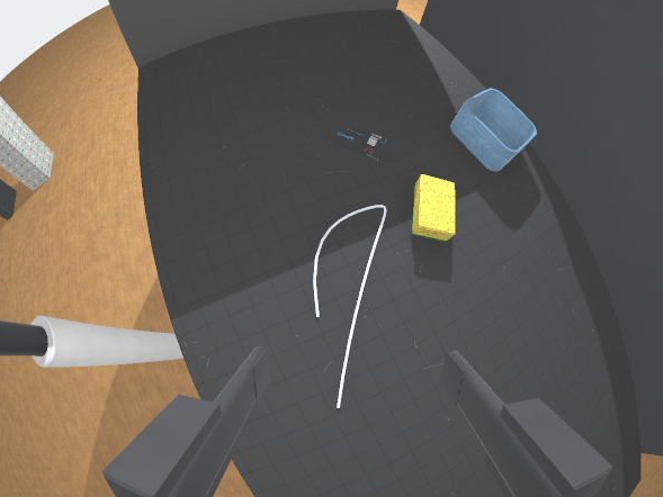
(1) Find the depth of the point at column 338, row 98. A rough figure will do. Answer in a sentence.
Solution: The point at column 338, row 98 has a depth from the camera of 49 cm.
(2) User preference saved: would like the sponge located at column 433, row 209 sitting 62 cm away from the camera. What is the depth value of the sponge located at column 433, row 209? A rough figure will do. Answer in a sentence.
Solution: In camera coordinates, the sponge located at column 433, row 209 has a depth of 39 cm.
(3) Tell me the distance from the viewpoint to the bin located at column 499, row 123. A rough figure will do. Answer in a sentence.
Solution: Seen from the camera, the bin located at column 499, row 123 lies at a depth of 51 cm.
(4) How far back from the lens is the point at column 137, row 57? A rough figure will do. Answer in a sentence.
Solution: The point at column 137, row 57 has a depth from the camera of 50 cm.
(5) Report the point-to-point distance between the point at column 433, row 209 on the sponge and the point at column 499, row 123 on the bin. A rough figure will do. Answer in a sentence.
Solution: Taking depth into account, the point at column 433, row 209 on the sponge and the point at column 499, row 123 on the bin are 34 cm apart.
